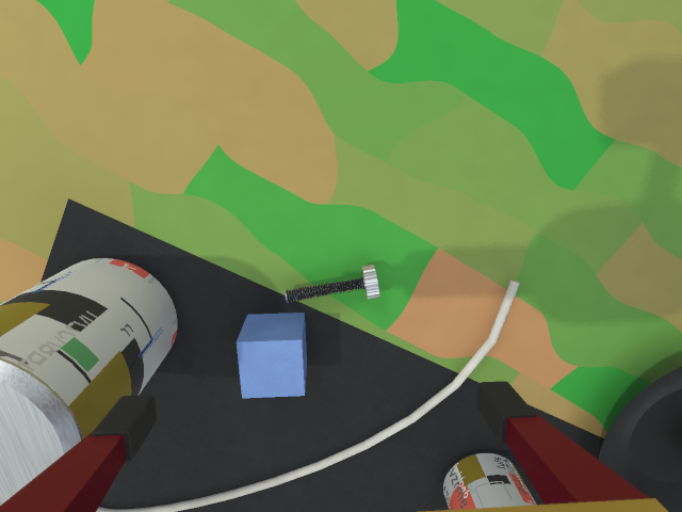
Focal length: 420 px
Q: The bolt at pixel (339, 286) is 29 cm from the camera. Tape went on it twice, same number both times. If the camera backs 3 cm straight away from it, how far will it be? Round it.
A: 32 cm
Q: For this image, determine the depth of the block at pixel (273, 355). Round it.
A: 27 cm
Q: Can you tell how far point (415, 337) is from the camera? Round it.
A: 32 cm
